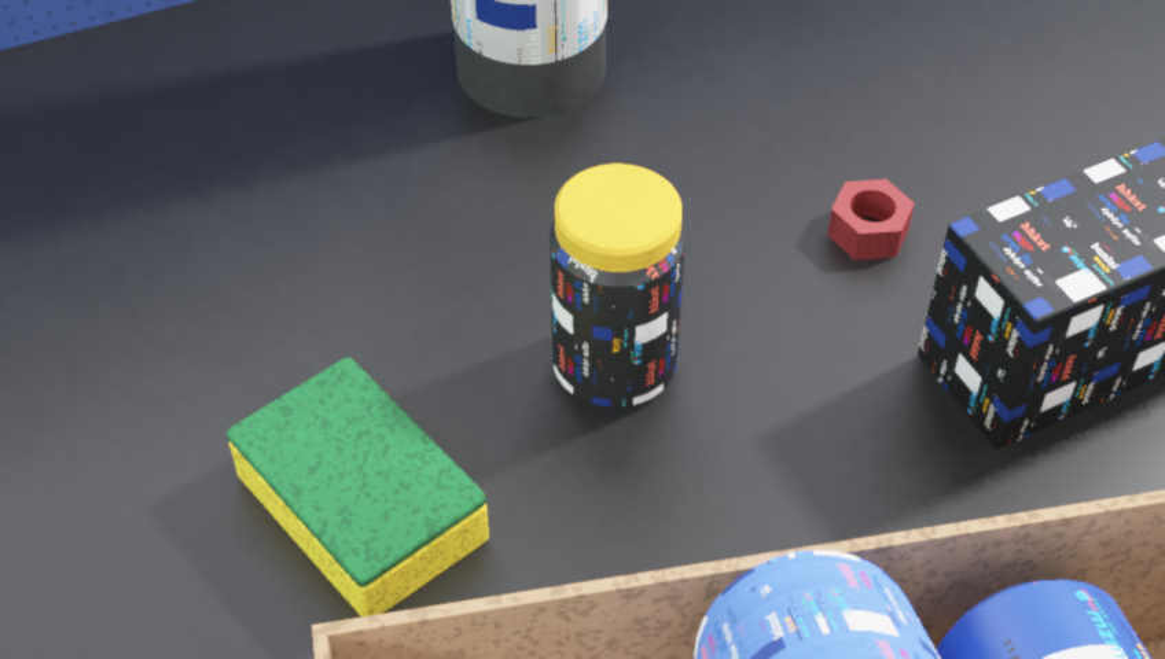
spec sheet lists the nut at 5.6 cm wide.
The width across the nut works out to 5.6 cm.
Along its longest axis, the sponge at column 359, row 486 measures 15.5 cm.
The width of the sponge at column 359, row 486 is 10.5 cm.
